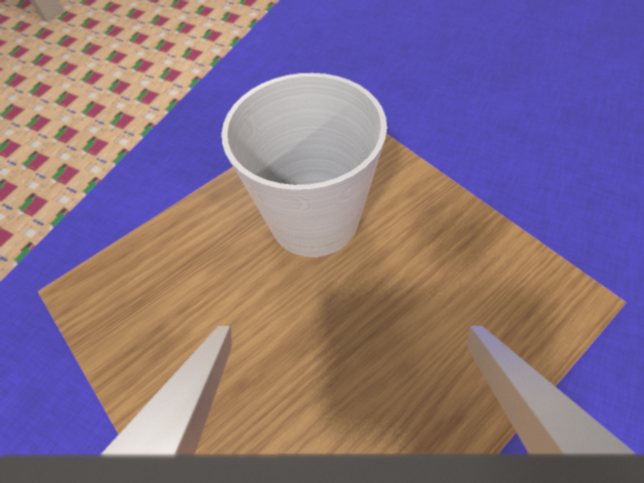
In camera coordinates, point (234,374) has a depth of 10.2 inches.
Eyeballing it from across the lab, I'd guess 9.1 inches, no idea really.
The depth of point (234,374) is 10.2 inches.
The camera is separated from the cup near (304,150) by 12 inches.
